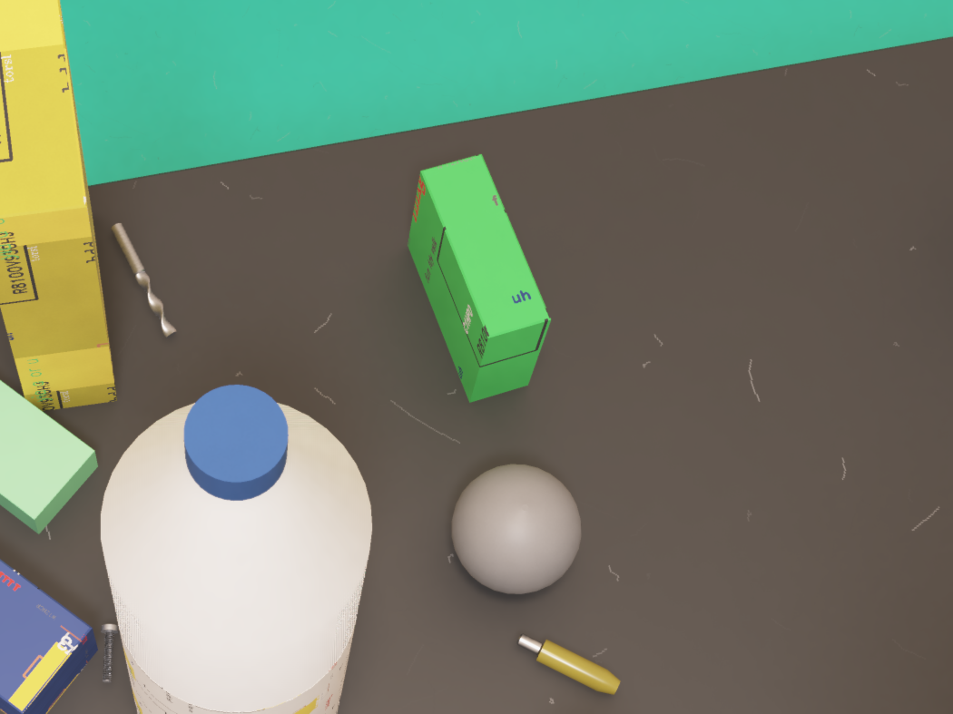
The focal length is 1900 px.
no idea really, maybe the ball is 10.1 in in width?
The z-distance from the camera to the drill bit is 35.6 in.
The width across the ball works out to 2.2 in.
